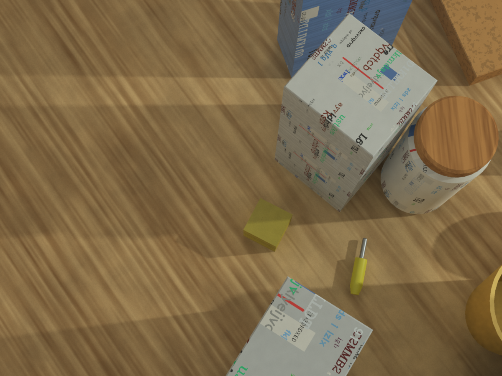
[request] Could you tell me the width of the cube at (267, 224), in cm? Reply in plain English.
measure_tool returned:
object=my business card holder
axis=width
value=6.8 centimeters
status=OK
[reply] That'd be about 3.1 centimeters.
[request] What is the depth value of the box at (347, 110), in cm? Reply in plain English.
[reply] The box at (347, 110) sits about 48.2 centimeters away.
